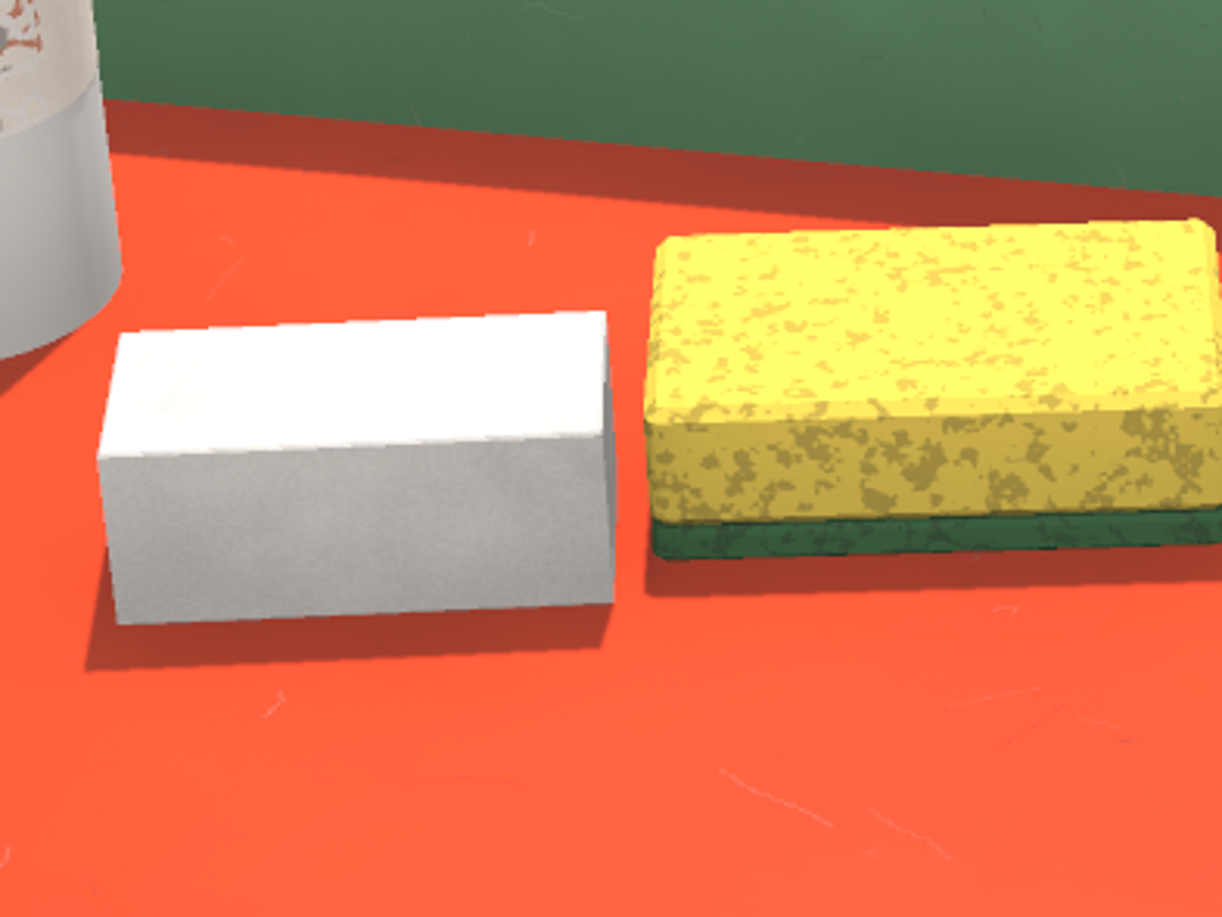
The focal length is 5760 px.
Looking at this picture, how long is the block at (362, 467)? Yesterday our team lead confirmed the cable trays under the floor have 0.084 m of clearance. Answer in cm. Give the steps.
Depth ~ 87.0 cm
Edges: (101, 479), (614, 457)
Span in pixels = sqrt((614 - 101)**2 + (479 - 457)**2) = 513 px
Real span = depth * span in pixels / focal length = 87.0 * 513 / 5760 = 7.7 cm
